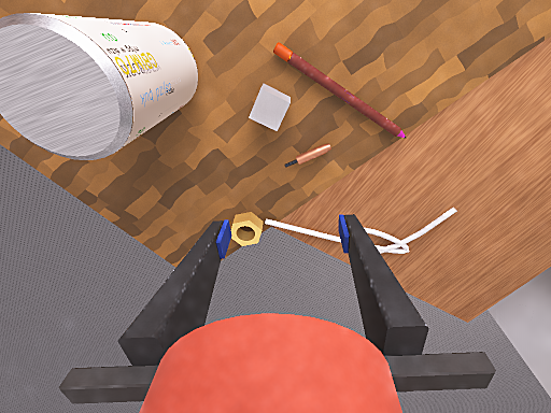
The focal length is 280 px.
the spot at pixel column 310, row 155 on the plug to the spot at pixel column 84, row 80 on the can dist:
17.9 centimeters
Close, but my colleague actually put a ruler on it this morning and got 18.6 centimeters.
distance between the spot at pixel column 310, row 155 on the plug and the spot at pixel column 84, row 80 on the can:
18.6 centimeters
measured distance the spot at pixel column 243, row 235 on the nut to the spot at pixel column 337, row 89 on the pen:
19 centimeters
